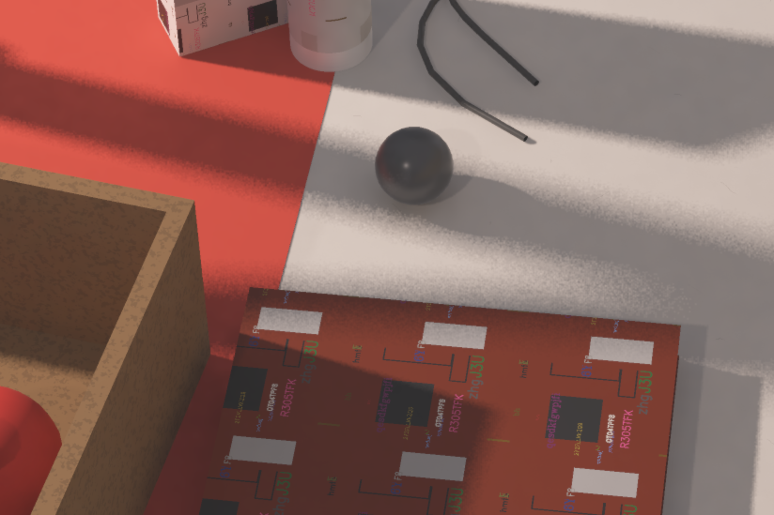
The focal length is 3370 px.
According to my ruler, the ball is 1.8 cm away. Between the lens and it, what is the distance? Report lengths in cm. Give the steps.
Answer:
1.8 cm can't be right, so I'll go by the picture.
Actual size ≈ 4.2 cm
Endpoints: (386, 193), (441, 137)
Size in the image = √((441 − 386)² + (193 − 137)²) = 78 px
Distance from the camera = focal length × actual size ÷ size in the image = 3370 × 4.2 ÷ 78 = 181.5 cm
